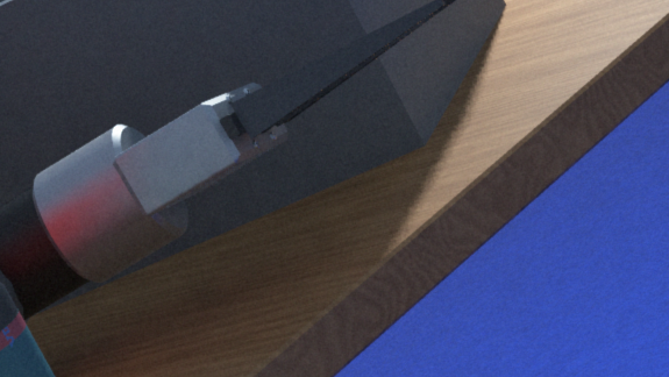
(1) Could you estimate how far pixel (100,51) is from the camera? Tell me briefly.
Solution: It's 7.2 feet away.
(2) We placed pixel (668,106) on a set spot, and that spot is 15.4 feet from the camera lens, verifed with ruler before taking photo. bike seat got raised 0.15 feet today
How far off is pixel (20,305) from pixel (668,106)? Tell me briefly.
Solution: Straight line: 9 feet.
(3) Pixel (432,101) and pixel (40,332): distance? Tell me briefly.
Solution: 0.8 feet
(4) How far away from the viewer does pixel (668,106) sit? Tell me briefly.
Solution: It's 15.4 feet.
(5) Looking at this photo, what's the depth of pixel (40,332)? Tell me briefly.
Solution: That's 7.1 feet.
